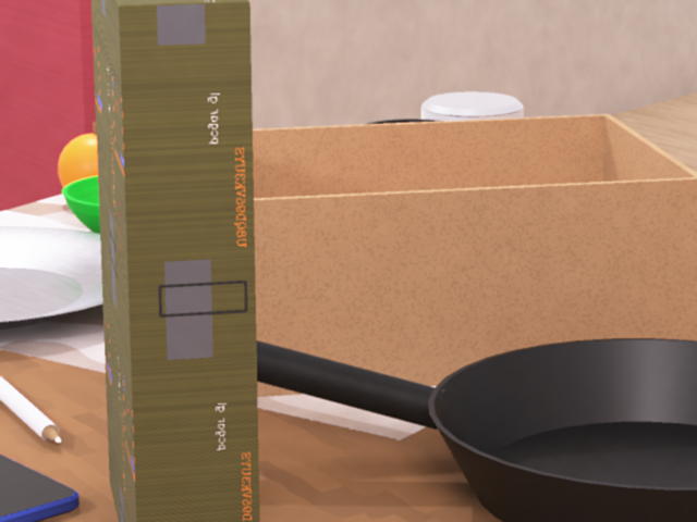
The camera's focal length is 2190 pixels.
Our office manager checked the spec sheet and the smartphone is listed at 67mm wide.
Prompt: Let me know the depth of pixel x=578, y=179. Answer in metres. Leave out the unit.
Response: 1.504

